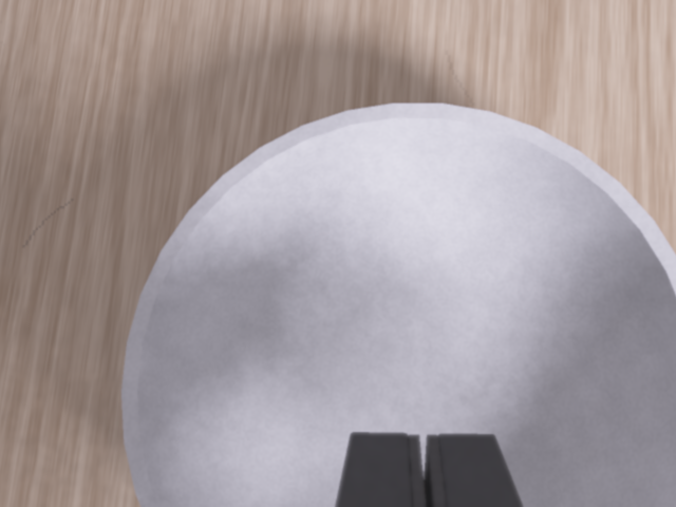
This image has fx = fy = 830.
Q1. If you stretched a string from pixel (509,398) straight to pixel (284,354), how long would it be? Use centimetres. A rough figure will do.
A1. 5 cm

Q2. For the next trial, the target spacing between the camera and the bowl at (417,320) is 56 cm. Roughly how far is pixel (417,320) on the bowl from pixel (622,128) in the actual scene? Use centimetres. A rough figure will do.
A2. 6 cm

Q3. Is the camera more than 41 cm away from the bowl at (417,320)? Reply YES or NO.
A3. NO

